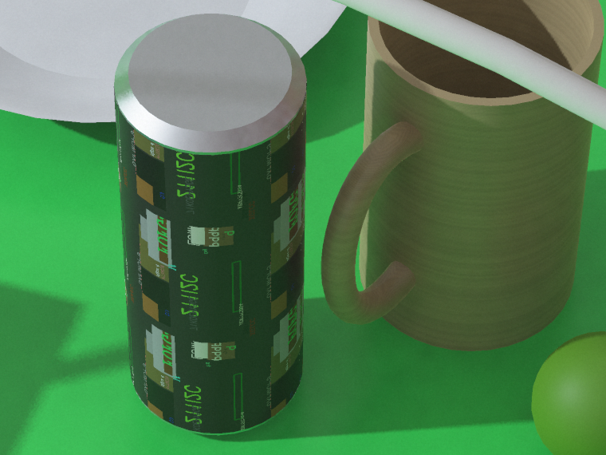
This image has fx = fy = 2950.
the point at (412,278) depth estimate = 90 centimeters.
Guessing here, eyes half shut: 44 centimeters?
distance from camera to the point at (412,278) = 90 centimeters.
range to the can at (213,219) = 81 centimeters.
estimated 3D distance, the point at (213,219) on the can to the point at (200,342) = 5 centimeters.
